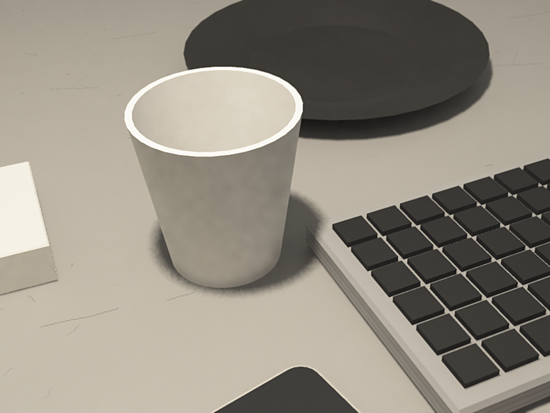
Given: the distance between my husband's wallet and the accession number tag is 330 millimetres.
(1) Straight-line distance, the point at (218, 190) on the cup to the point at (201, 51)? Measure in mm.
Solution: Around 239 millimetres
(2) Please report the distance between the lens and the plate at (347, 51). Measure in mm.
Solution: Around 570 millimetres
